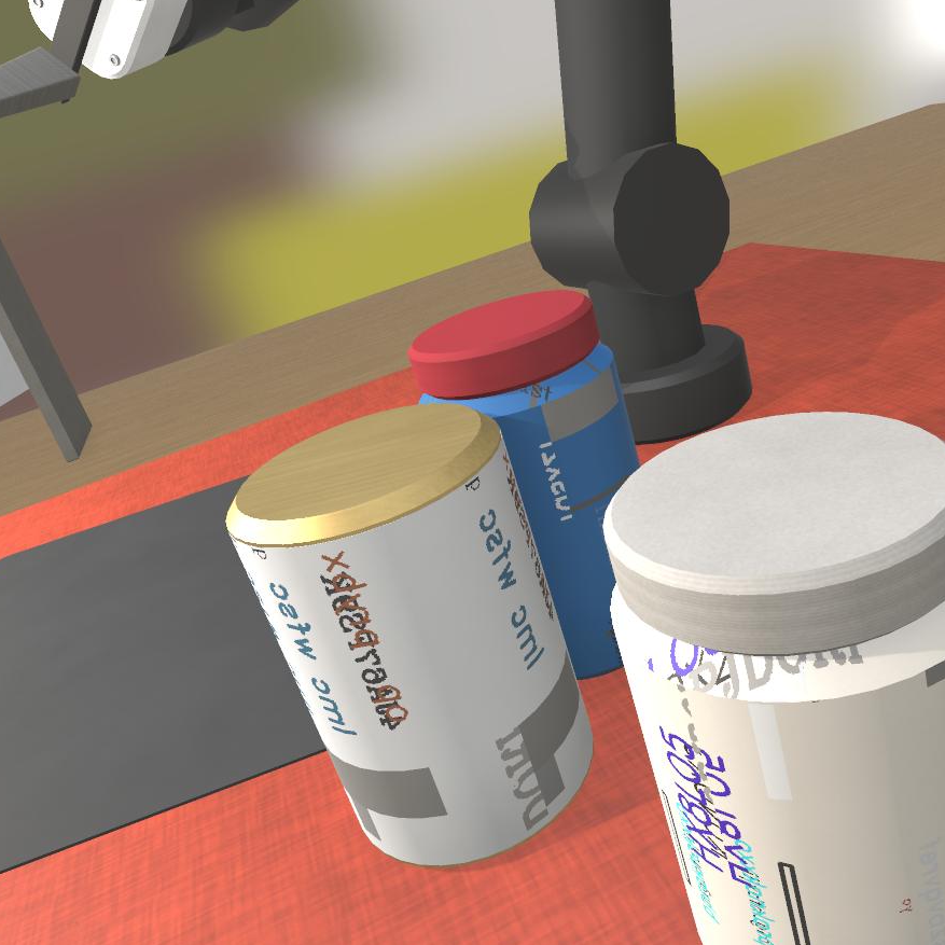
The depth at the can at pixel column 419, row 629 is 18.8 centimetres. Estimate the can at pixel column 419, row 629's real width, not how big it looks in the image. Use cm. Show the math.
Distance from the camera = 18.8 cm (given)
Edges: (302, 692), (546, 582)
Size in the image = √((546 − 302)² + (692 − 582)²) = 268 px
Focal length ≈ 880 px
Actual size = distance from the camera × size in the image ÷ focal length = 18.8 × 268 ÷ 880 = 5.7 cm
